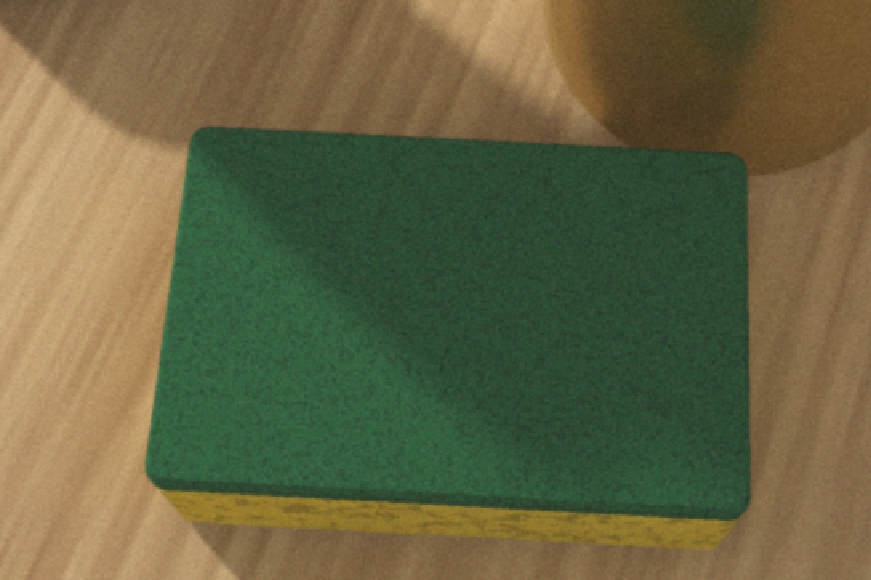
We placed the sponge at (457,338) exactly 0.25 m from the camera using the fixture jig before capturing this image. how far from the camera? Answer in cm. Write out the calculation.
Distance = 25.0 cm (your figure)
Answer: 25.0 cm
